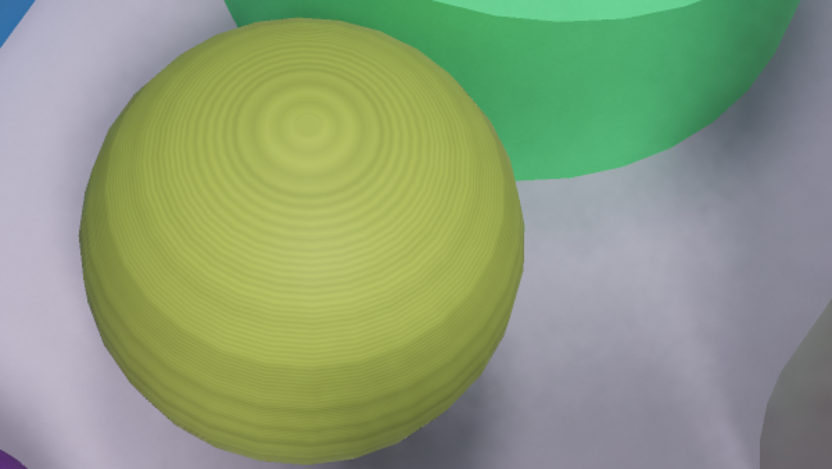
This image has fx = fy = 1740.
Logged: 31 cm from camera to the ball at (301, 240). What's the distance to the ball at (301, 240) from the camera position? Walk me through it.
Depth ~ 31.0 cm, as given
Answer: 31.0 cm
